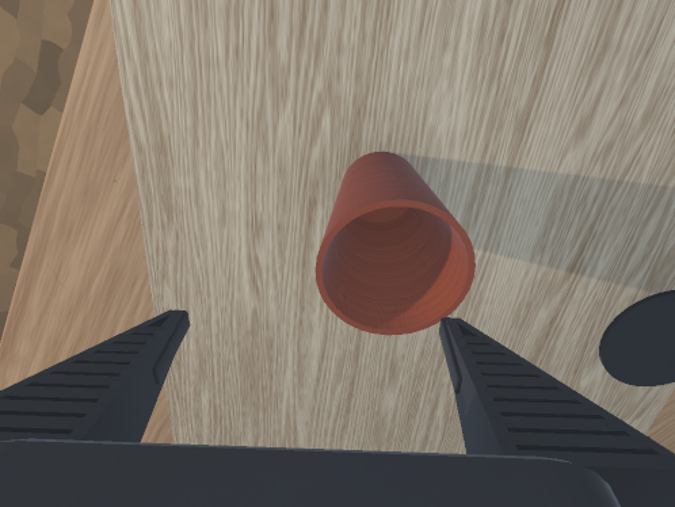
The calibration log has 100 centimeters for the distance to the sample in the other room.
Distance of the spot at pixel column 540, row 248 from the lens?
Approximately 30.6 centimeters.

